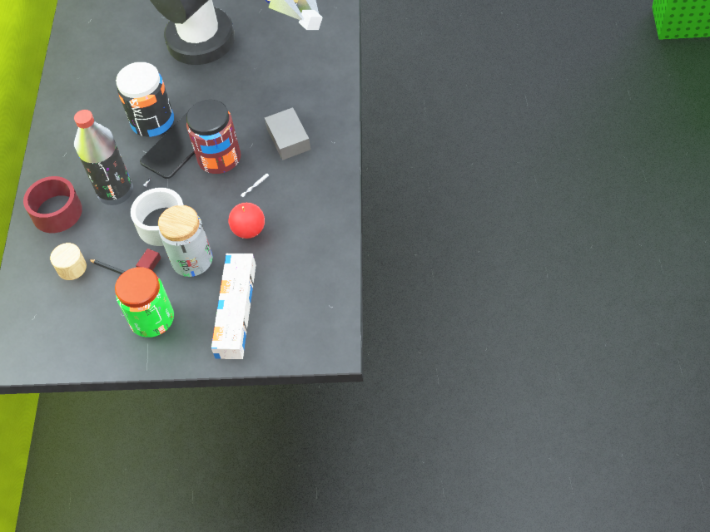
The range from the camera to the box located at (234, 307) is 1.76 meters.
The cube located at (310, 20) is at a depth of 1.83 meters.
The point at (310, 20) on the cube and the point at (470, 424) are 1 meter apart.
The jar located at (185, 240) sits 1.67 meters from the camera.
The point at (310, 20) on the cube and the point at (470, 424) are 1 meter apart.
